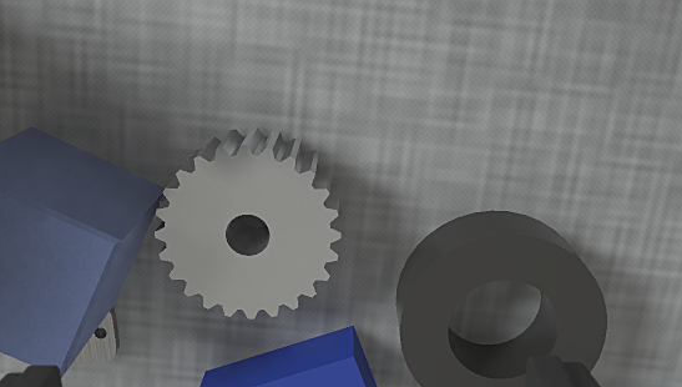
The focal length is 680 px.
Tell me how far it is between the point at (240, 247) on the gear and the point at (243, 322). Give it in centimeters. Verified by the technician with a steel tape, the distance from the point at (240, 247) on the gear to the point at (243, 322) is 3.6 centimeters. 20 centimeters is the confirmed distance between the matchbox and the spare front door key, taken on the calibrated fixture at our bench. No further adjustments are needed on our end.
3.6 centimeters
